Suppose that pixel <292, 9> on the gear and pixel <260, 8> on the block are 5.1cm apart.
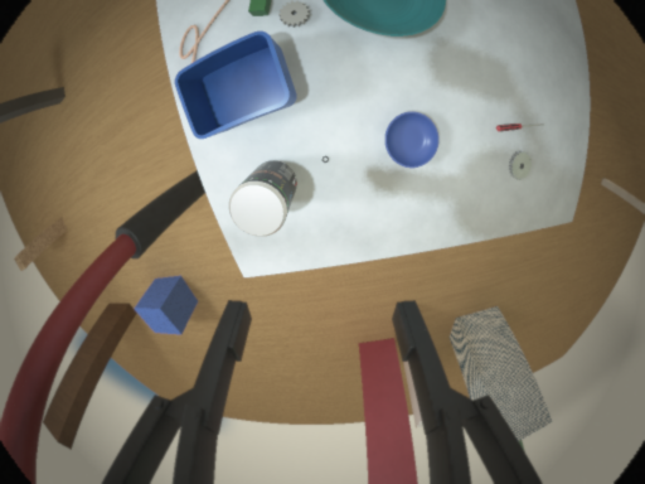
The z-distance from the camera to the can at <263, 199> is 30cm.
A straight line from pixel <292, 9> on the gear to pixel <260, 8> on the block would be 5.1cm long.
